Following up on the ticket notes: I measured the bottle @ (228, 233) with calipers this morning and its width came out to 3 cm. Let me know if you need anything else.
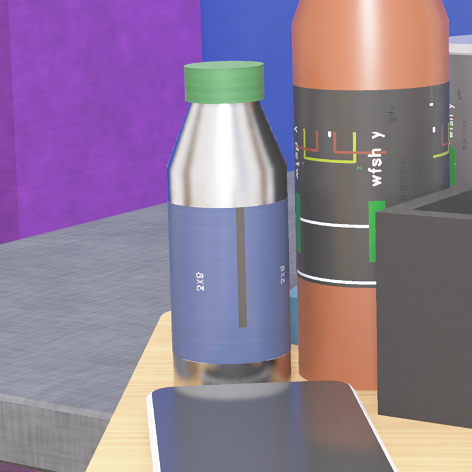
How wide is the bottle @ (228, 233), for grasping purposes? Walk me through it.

True span ≈ 3.0 cm, as given
Answer: 3.0 cm
